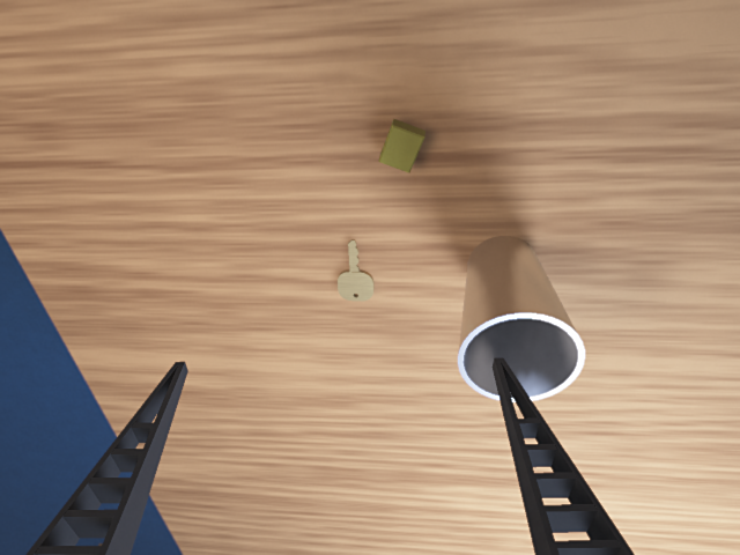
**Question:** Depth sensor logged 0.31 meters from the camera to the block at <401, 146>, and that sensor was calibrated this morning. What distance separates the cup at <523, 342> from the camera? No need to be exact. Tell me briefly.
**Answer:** Relative to the camera, the cup at <523, 342> sits at a depth of 0.34 meters.

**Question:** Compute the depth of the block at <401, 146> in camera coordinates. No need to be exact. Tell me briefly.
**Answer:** The block at <401, 146> sits 0.31 meters from the camera.

